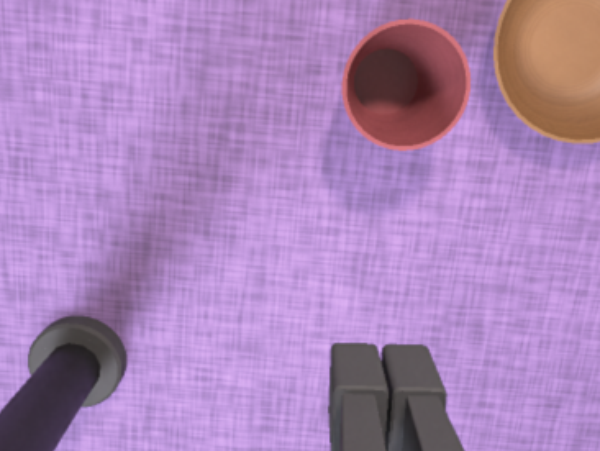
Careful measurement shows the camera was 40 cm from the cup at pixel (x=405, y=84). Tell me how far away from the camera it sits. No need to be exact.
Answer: 40 cm
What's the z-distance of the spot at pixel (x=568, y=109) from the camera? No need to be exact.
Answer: Around 40 cm
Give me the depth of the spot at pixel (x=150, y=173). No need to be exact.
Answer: Around 43 cm
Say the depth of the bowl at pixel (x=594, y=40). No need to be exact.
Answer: Around 39 cm
